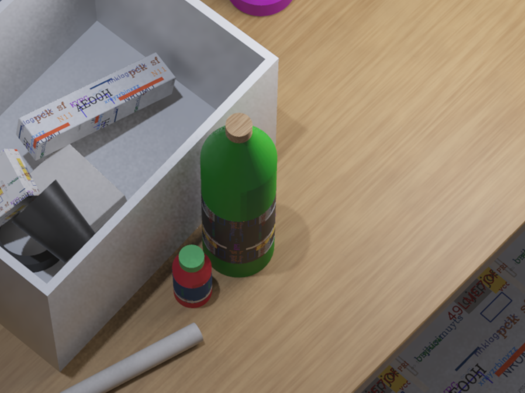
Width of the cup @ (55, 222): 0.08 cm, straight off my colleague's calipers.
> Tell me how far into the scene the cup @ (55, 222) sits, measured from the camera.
I'd say 2.9 metres.
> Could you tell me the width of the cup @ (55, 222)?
That 0.08 cm doesn't fit this picture. I'd estimate 0.08 metres.
